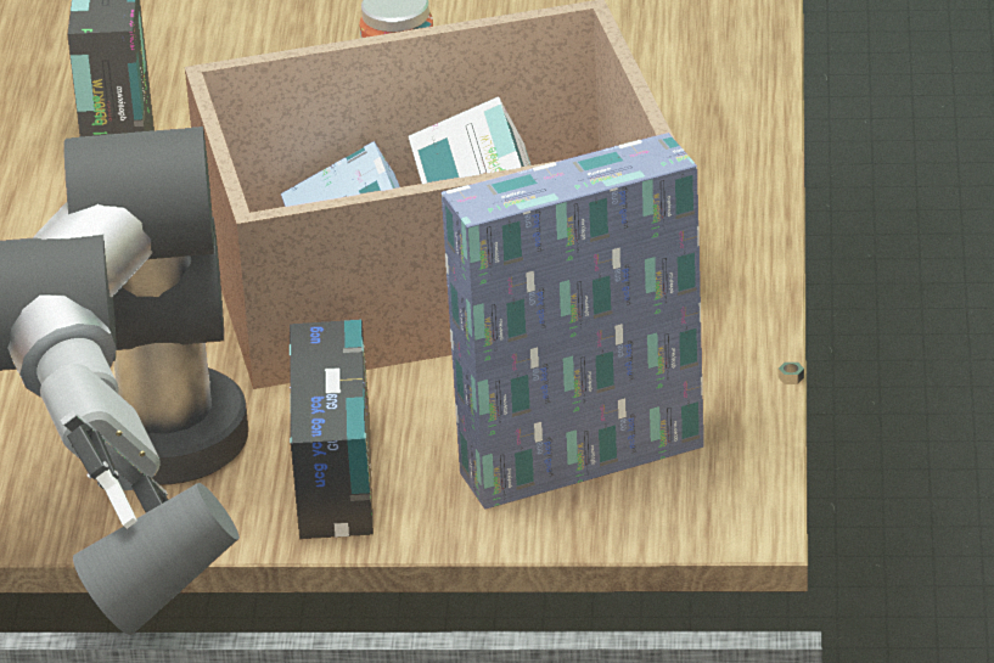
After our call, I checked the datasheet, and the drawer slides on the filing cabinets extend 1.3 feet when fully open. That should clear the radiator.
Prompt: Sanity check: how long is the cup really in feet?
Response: My estimate is 0.4 feet.

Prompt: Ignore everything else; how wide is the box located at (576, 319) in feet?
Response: 0.7 feet wide.

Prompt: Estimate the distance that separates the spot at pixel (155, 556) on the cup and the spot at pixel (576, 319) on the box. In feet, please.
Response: It's about 1.5 feet.

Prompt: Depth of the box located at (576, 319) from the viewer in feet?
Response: That's 11.2 feet.

